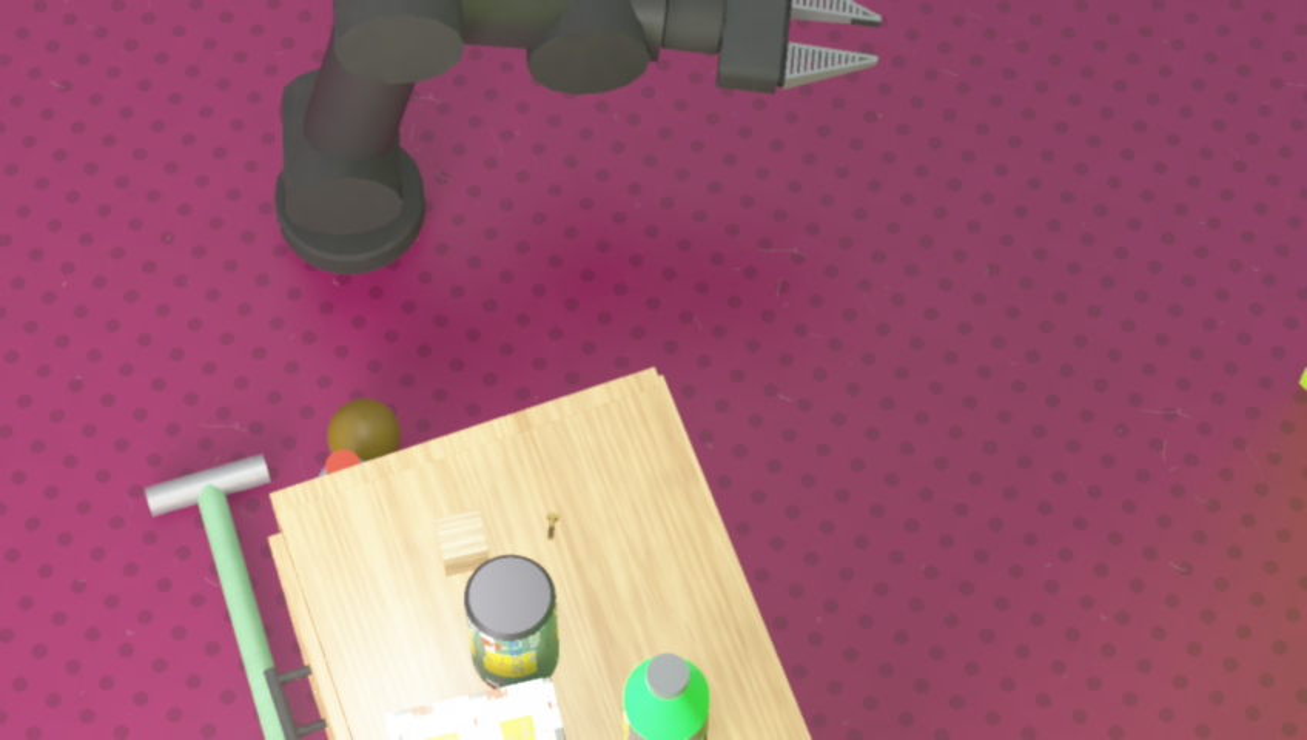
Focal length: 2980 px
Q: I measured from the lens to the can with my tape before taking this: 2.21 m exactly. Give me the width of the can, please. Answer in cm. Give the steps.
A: Distance ≈ 221.0 cm, as given
Endpoints: (467, 626), (557, 614)
Apparent span = √((557 - 467)² + (626 - 614)²) = 91 px
Real span = distance × apparent span / focal length = 221.0 × 91 / 2980 = 6.7 cm
